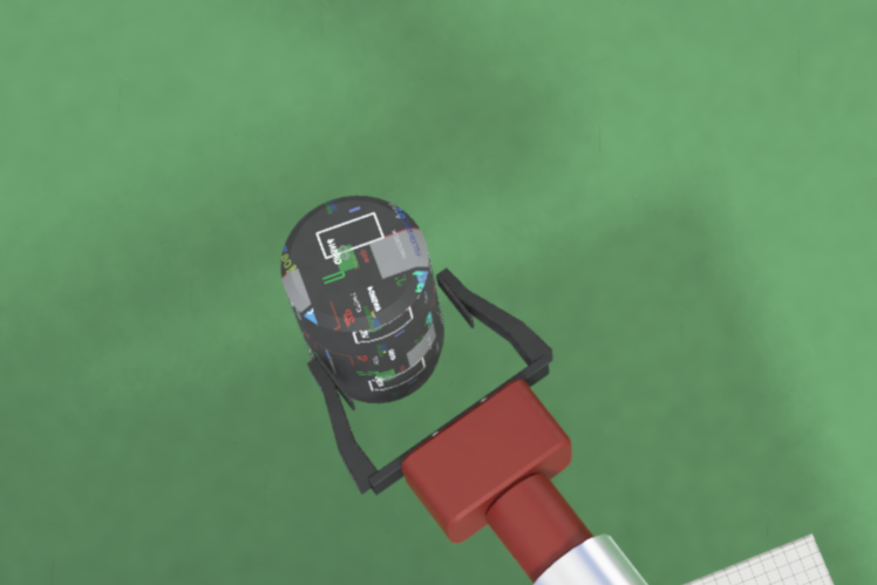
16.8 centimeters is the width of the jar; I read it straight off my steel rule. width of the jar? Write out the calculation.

Actual span = 16.8 cm (your figure)
There's nothing to calculate: the width is 16.8 cm.
